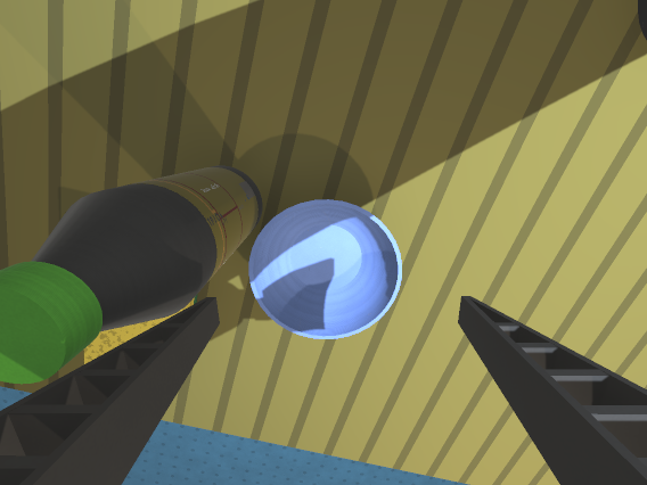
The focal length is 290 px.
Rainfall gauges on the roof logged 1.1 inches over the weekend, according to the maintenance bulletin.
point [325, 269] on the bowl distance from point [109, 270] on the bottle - 6.5 inches
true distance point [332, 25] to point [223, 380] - 12.3 inches
